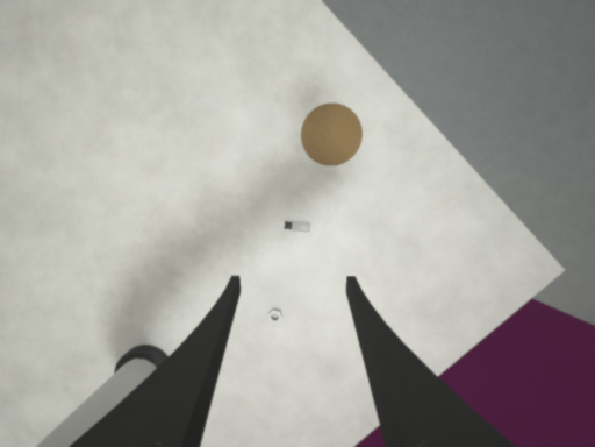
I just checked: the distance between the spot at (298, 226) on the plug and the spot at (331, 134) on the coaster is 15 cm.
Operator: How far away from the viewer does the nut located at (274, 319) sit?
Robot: Roughly 45 cm.
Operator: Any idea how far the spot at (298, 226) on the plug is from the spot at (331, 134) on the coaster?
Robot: 15 cm.
